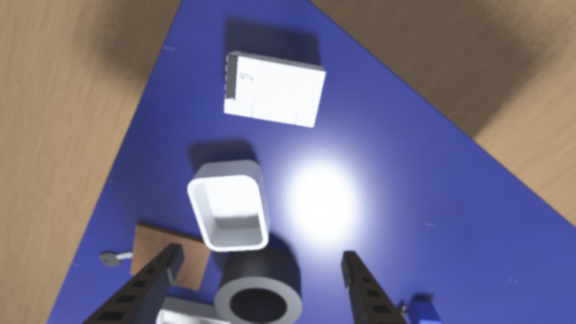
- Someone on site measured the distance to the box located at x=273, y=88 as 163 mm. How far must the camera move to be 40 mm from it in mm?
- 123 mm
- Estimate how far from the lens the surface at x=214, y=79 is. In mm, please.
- 187 mm
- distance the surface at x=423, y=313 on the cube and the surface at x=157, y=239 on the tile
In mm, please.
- 304 mm
